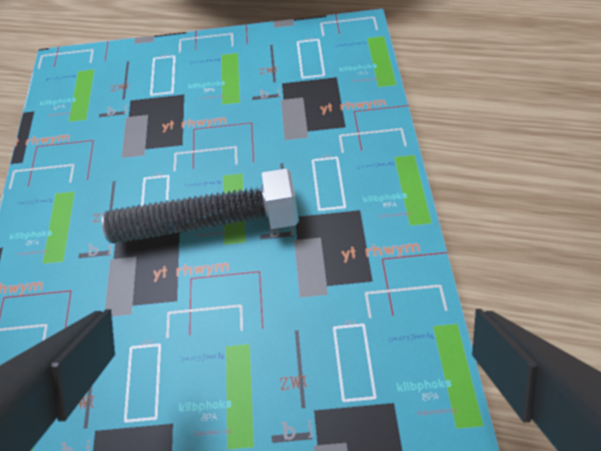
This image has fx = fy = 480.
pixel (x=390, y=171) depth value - 176 mm
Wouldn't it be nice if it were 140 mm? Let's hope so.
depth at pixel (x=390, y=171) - 176 mm
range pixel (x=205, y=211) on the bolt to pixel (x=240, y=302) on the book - 32 mm
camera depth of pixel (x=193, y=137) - 189 mm
